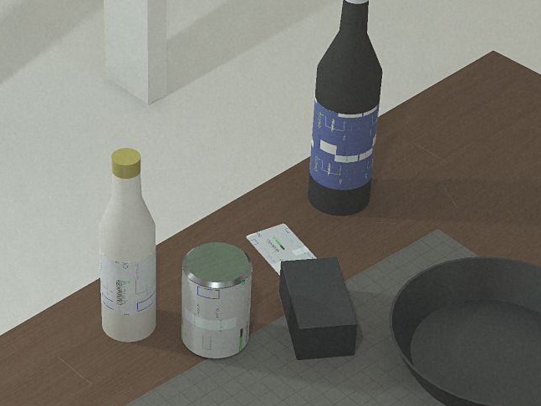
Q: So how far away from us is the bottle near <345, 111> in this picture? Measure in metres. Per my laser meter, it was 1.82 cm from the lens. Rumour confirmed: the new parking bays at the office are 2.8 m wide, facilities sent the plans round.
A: That 1.82 cm doesn't fit this picture. I'd estimate 1.82 m.
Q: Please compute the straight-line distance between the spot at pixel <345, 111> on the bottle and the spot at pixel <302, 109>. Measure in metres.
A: 1.39 m
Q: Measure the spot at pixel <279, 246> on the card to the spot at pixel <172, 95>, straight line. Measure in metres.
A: 1.41 m
